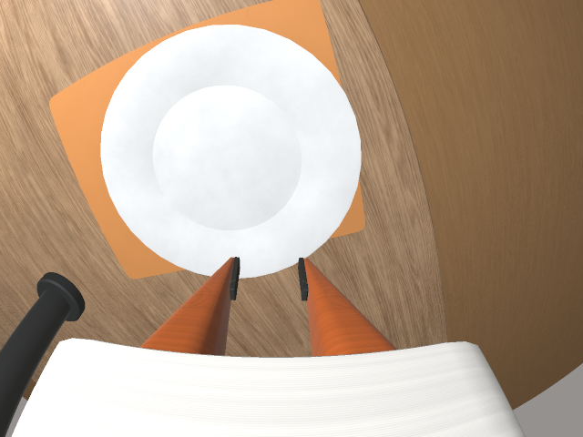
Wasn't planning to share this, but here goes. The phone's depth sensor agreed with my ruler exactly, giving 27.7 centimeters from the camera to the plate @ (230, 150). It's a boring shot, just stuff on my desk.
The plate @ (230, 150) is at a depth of 27.7 centimeters.
